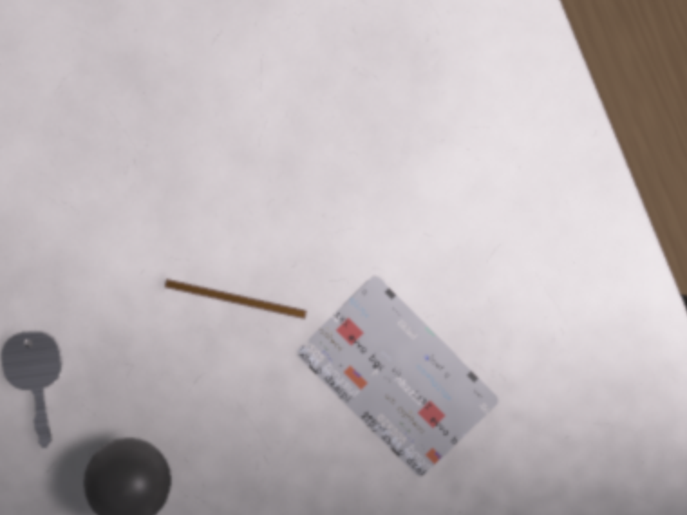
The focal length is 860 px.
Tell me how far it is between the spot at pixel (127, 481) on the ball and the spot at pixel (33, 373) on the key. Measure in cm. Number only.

7.3

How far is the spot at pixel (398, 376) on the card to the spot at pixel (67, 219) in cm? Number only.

17.4

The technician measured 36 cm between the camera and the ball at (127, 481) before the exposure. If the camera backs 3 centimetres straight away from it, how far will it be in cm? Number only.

39

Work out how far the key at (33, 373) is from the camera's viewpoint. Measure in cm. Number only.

38.8

